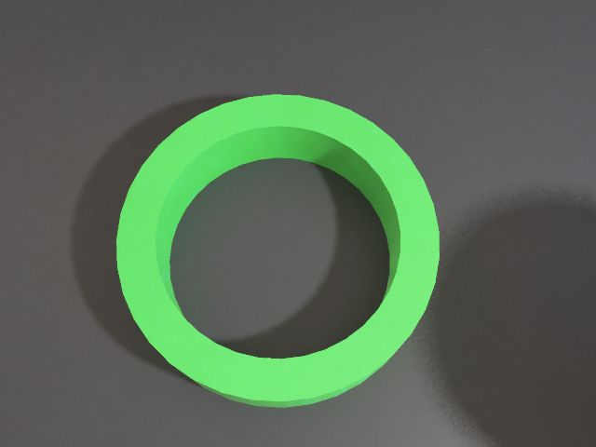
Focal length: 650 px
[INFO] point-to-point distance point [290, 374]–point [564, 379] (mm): 92
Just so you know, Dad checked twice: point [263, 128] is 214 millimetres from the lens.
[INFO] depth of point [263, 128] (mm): 214
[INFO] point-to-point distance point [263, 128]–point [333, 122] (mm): 23
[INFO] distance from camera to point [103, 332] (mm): 214
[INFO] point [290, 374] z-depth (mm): 186
